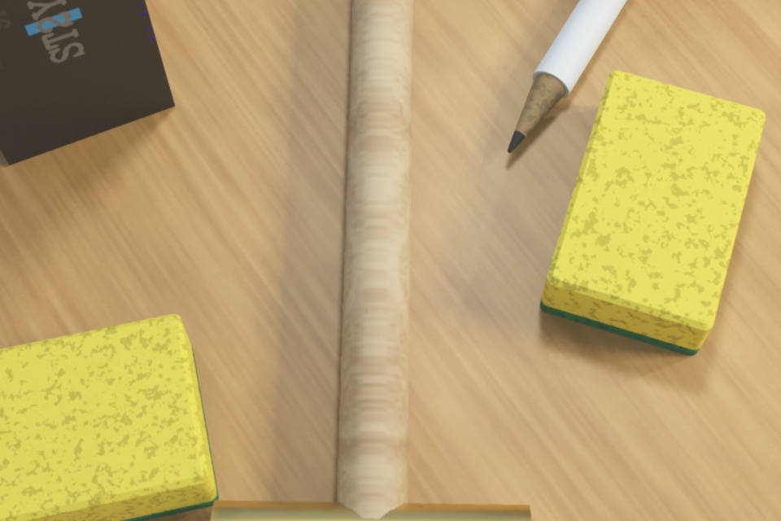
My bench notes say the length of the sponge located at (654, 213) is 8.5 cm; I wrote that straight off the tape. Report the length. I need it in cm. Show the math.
Actual span ≈ 8.5 cm (as stated)
No estimate is needed, so the answer is 8.5 cm.
